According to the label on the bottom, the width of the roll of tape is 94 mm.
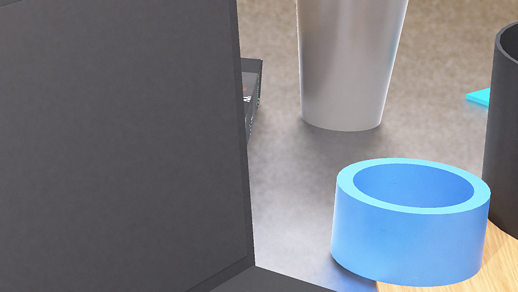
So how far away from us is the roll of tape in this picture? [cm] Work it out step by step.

Actual span = 9.4 cm (as stated)
Endpoints: (333, 212), (485, 231)
Apparent span = √((485 − 333)² + (231 − 212)²) = 153 px
Focal length ≈ 1660 px
Distance = focal length × actual span / apparent span = 1660 × 9.4 / 153 = 102.0 cm
